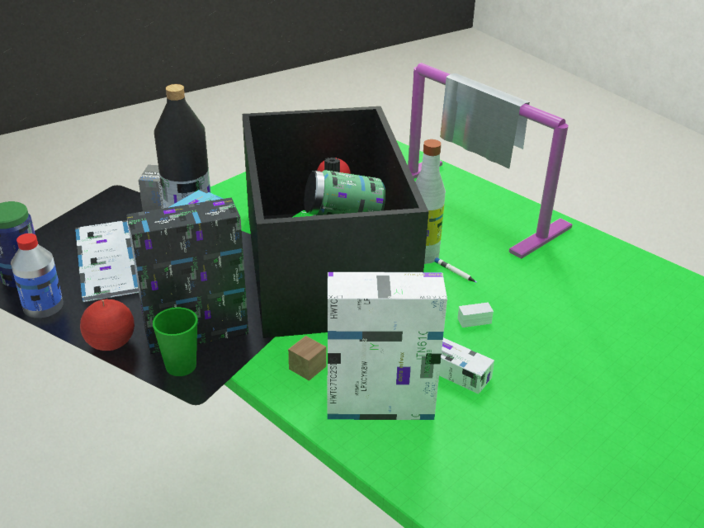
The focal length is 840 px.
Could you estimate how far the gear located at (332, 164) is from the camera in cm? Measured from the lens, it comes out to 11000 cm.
Roughly 149 cm. The 11000 cm figure must have the wrong number or unit.

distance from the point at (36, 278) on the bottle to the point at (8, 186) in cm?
About 239 cm.

